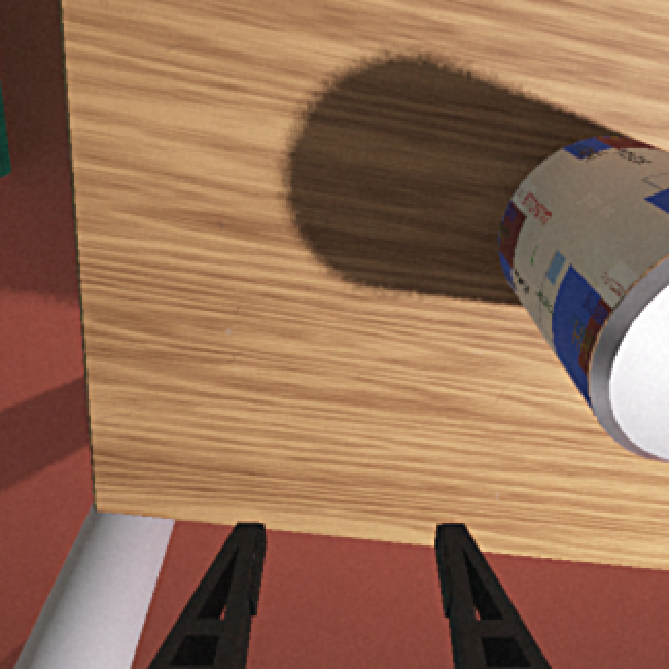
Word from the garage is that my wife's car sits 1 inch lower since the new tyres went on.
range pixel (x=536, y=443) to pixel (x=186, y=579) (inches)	43.6
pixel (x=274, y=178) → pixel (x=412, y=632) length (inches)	52
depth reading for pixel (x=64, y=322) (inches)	37.1
